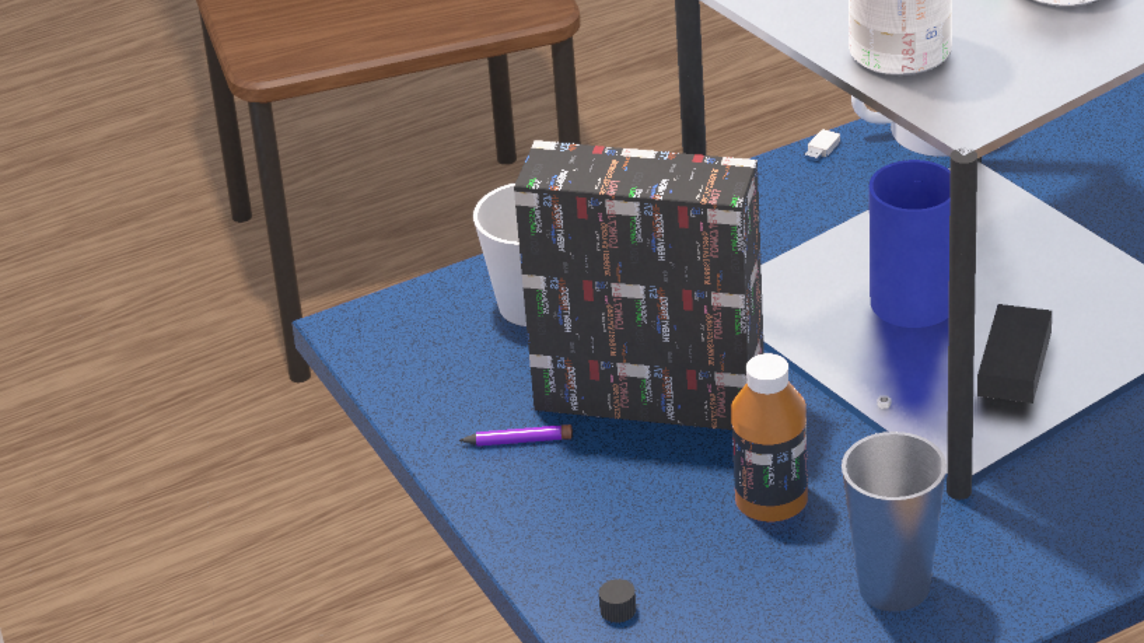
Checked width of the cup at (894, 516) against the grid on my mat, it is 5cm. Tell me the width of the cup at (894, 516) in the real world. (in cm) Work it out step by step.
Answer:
Real size ≈ 5.0 cm (from the question)
There's nothing to calculate: the width is 5.0 cm.
